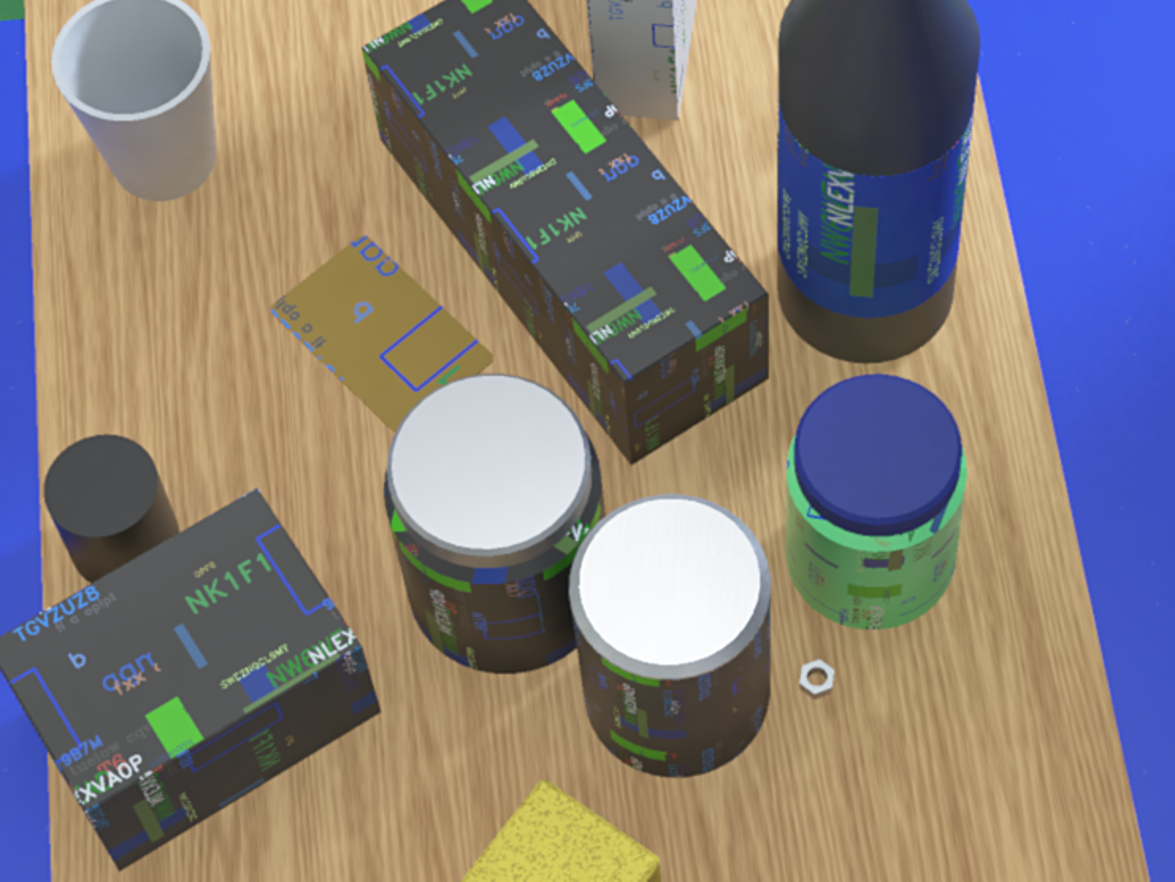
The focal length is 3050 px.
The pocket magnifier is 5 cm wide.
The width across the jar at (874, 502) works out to 7 cm.
